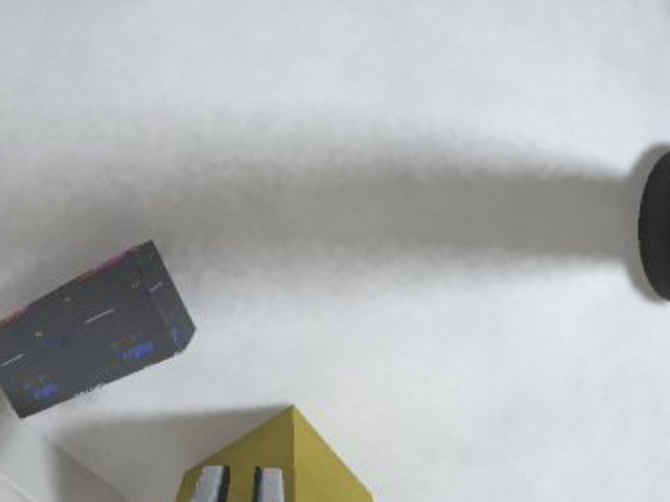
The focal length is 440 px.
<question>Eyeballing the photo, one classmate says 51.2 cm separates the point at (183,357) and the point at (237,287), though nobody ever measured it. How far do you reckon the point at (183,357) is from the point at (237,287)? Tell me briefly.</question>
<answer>It's about 4.2 cm.</answer>
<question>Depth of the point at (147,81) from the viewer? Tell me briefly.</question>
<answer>16.7 cm or so.</answer>
